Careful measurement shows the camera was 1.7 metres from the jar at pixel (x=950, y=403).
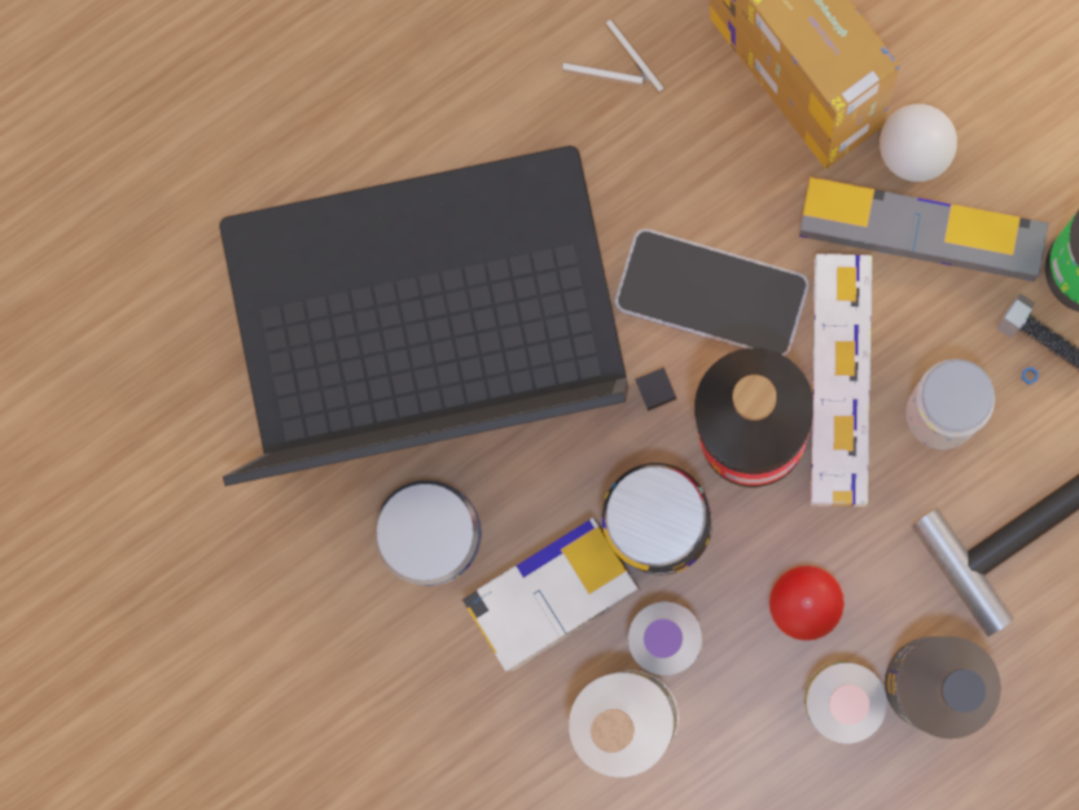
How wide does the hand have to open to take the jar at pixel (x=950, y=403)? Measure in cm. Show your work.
Depth ≈ 170.0 cm (from the question)
Edge pixels: (923, 377), (976, 430)
Size in pixels = √((976 − 923)² + (430 − 377)²) = 75 px
Focal length ≈ 2390 px
Real size = depth × size in pixels ÷ focal length = 170.0 × 75 ÷ 2390 = 5.3 cm
